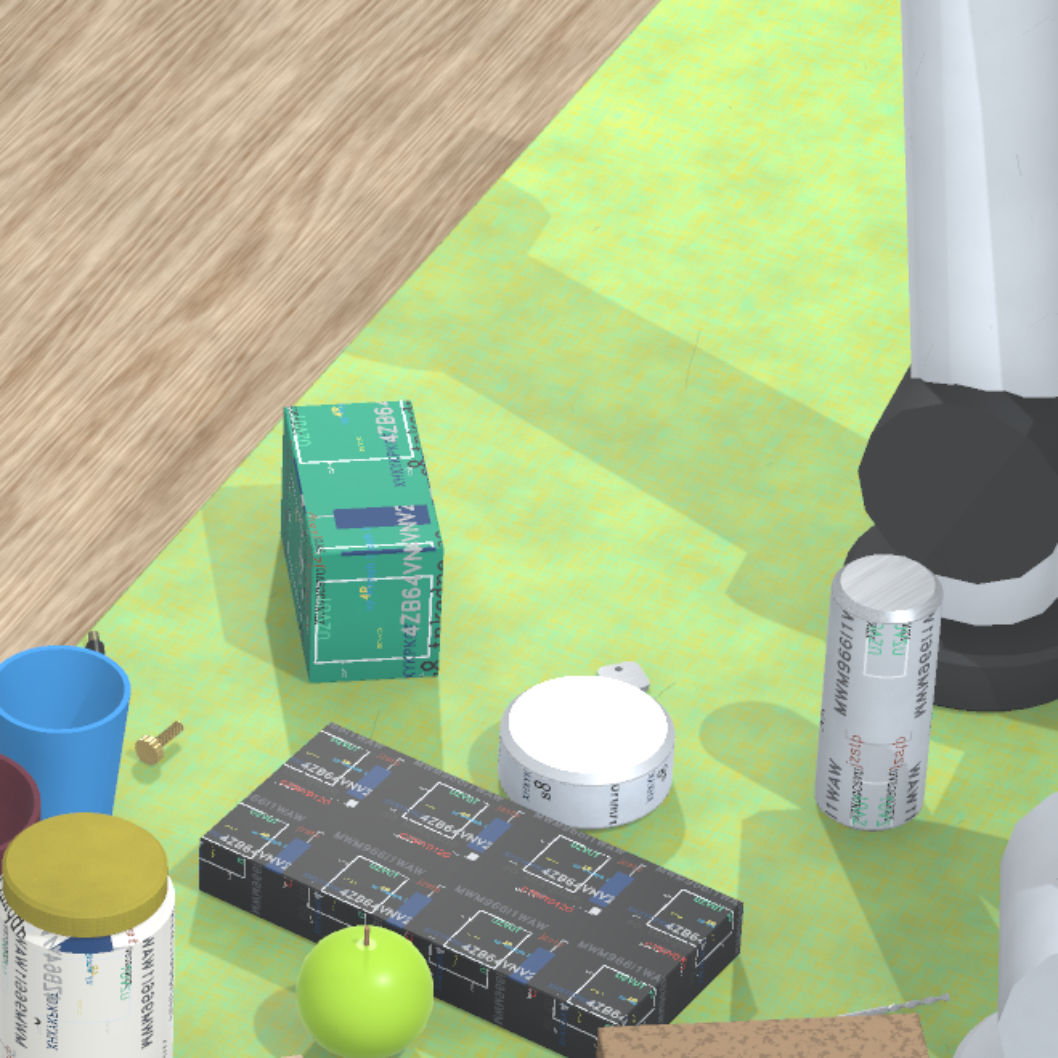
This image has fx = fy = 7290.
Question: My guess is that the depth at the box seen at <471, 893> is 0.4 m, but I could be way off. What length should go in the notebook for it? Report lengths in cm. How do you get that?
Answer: Distance from the camera ≈ 345.3 cm
Edges: (243, 799), (694, 997)
Size in the image = √((694 − 243)² + (997 − 799)²) = 493 px
True size = distance from the camera × size in the image ÷ focal length = 345.3 × 493 ÷ 7290 = 23.4 cm
